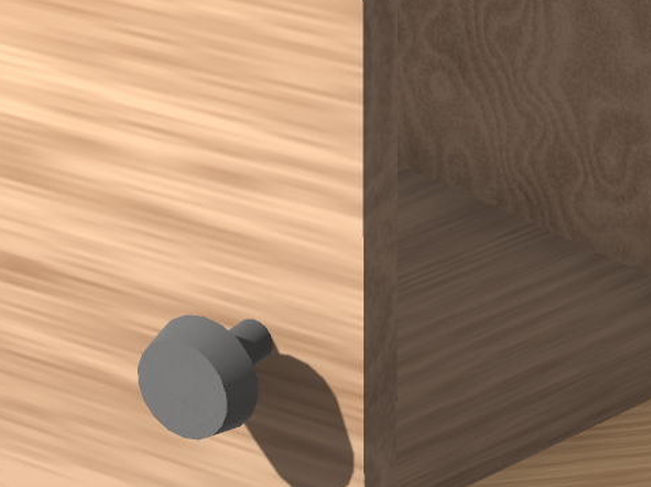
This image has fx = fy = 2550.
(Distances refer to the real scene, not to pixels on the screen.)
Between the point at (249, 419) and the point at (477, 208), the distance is 62.1 centimetres.
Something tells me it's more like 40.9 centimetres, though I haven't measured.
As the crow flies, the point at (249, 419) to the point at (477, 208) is 62.1 centimetres.
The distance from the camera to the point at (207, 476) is 59.9 centimetres.
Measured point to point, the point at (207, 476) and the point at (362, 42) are 12.5 centimetres apart.
